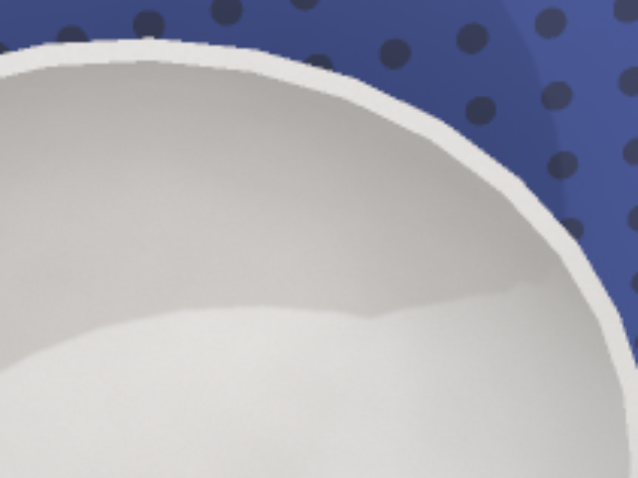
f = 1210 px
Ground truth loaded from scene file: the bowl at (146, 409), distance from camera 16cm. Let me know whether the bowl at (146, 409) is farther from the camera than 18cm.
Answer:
Nope
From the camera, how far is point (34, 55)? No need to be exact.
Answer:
11cm
